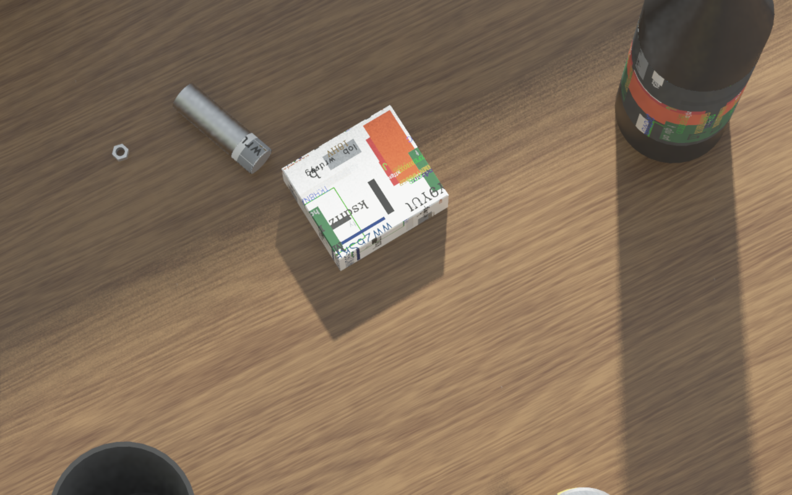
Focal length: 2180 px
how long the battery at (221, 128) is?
0.07 meters
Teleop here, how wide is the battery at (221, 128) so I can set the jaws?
0.02 meters
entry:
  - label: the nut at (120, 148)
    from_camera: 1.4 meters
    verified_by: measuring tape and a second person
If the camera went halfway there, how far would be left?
0.7 meters
